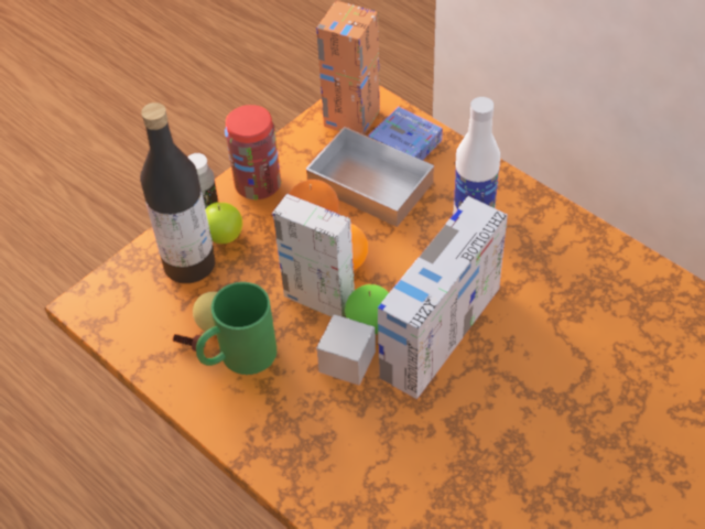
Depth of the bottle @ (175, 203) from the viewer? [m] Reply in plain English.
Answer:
Somewhere near 1.47 meters.
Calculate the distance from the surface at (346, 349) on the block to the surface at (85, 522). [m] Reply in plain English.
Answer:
roughly 1.18 meters
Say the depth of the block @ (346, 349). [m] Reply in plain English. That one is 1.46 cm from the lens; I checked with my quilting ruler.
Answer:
1.46 cm can't be right. It looks like about 1.46 meters.
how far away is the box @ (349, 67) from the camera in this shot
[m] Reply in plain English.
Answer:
That's 1.67 meters.
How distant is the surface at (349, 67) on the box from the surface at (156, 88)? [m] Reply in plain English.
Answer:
Roughly 1.68 meters.
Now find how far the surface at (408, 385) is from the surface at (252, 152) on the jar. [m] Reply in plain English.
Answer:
Looks like 0.41 meters.
